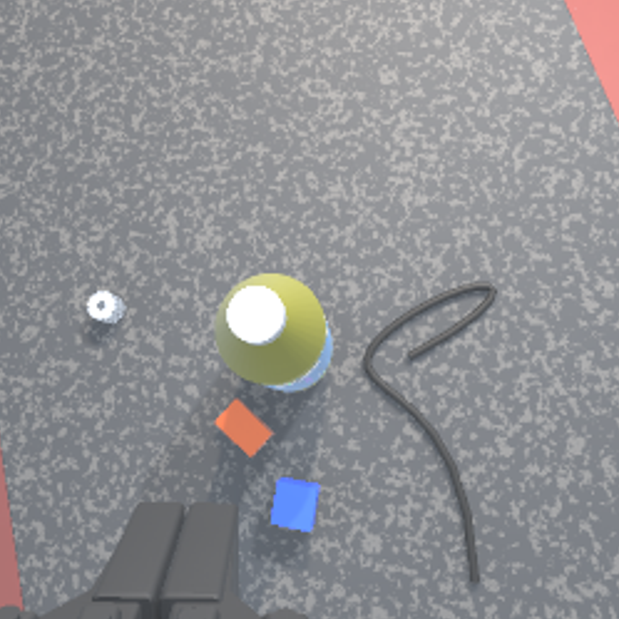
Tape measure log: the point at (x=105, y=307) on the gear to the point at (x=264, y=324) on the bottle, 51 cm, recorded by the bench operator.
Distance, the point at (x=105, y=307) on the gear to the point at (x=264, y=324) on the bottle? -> Measured in 3D, the distance from the point at (x=105, y=307) on the gear to the point at (x=264, y=324) on the bottle is 51 cm.
